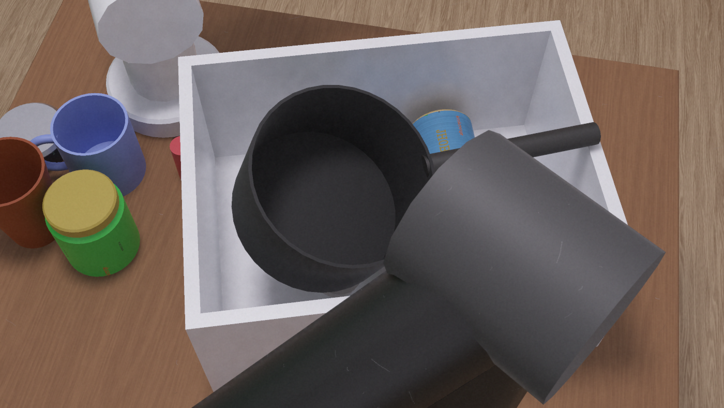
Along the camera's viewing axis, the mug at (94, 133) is 1.003 meters out.
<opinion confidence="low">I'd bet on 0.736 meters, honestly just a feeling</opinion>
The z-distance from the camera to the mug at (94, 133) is 1.003 meters.
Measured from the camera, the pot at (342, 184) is 0.838 meters away.
